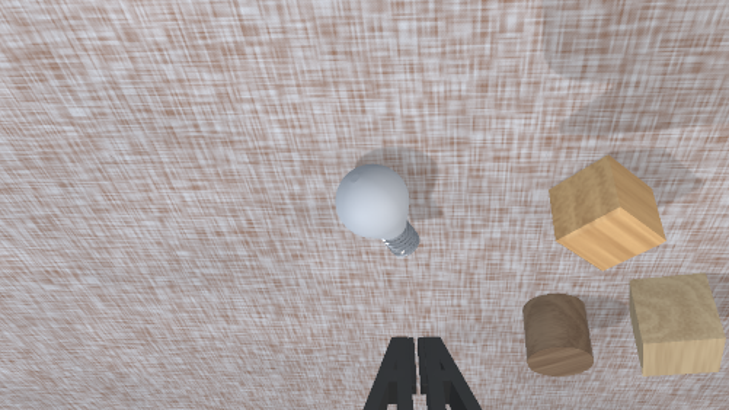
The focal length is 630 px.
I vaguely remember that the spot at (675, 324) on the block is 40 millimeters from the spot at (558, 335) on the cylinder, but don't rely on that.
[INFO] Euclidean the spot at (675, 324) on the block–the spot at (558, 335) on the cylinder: 45 millimeters
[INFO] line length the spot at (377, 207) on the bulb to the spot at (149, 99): 82 millimeters
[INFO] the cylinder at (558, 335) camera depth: 260 millimeters
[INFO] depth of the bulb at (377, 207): 202 millimeters
